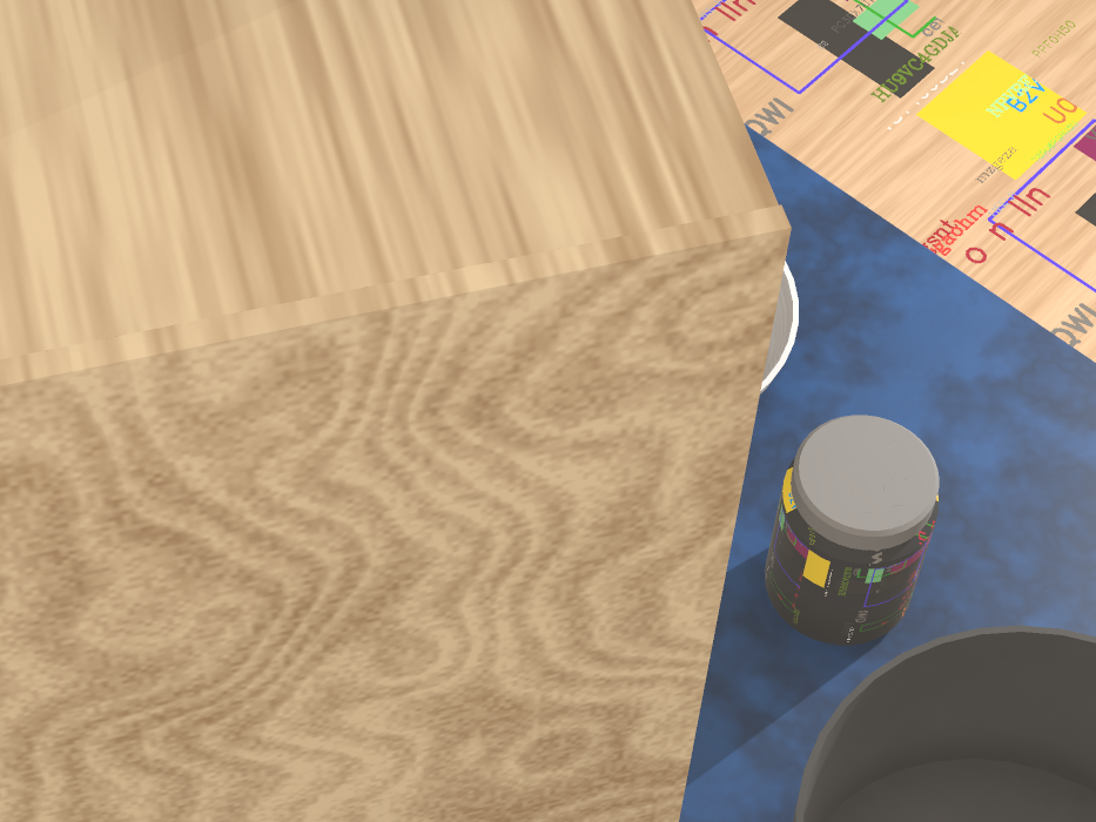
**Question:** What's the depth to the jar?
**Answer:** Roughly 102.5 centimetres.

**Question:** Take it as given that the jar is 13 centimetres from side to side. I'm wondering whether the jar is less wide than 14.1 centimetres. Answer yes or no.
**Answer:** Yes.

